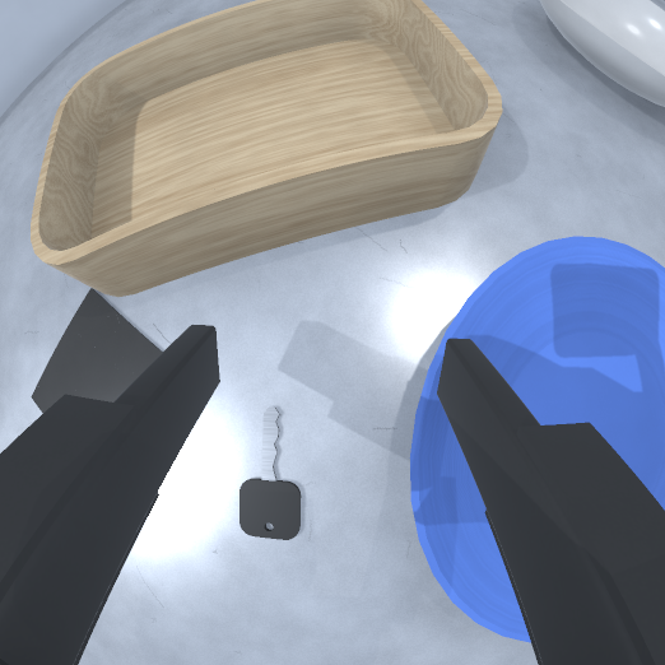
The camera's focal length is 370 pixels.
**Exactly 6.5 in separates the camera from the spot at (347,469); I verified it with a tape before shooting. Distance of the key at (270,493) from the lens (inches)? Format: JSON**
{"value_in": 6.4}

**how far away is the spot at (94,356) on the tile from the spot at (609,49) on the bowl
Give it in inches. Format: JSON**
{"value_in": 16.2}

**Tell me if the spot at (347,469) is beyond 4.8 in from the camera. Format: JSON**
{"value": true}

